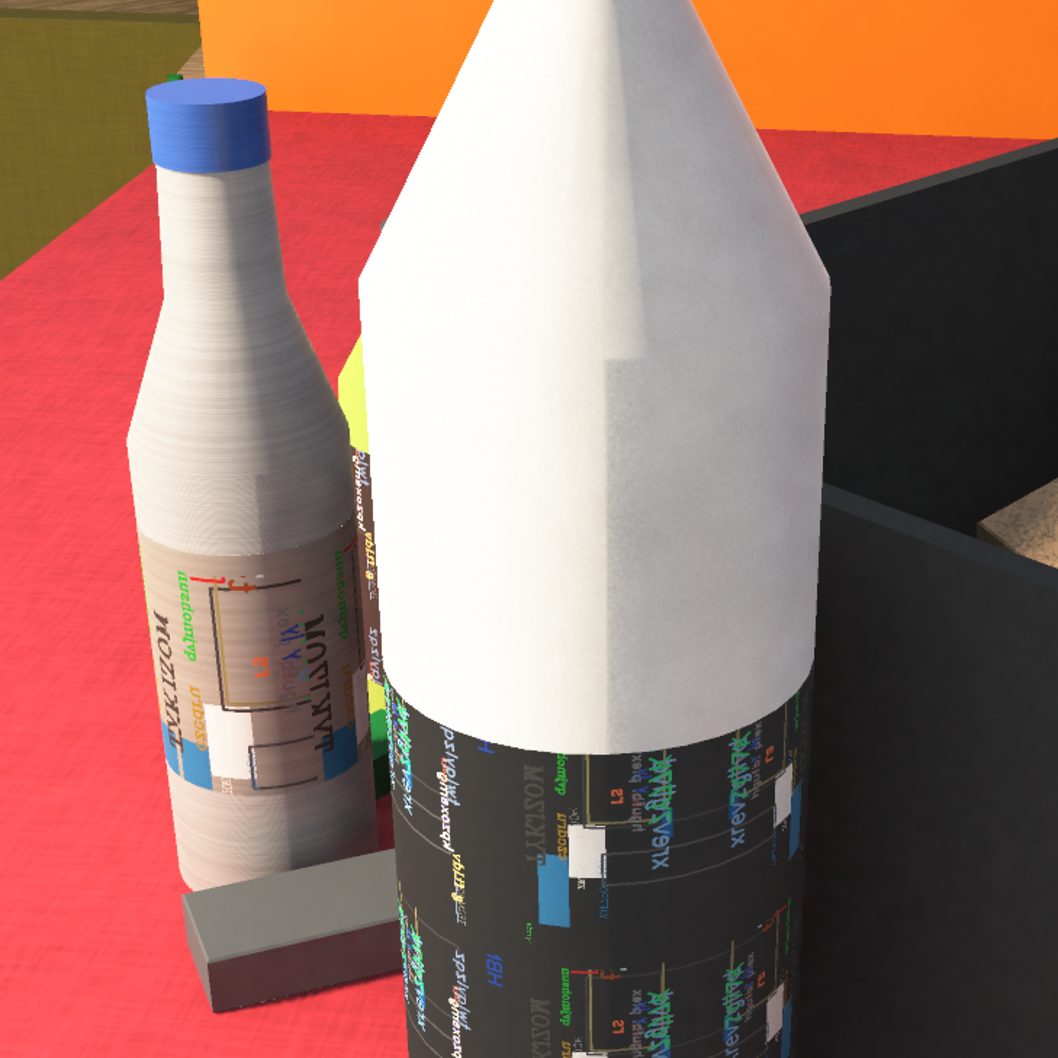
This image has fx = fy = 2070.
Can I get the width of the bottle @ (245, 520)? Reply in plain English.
Just about 58 mm.
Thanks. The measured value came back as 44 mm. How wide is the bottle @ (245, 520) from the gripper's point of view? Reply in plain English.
44 mm
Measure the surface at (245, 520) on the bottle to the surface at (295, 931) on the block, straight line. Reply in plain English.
It comes to 86 mm.
